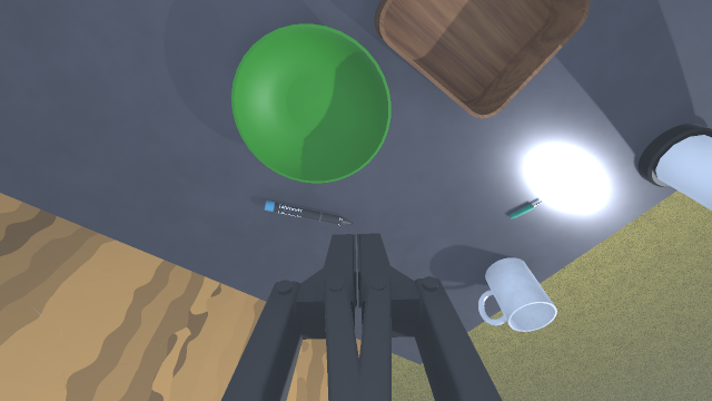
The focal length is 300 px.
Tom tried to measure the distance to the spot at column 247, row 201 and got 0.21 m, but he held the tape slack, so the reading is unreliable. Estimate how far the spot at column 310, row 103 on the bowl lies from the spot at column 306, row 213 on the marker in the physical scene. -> 0.162 m
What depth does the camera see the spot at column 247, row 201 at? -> 0.457 m
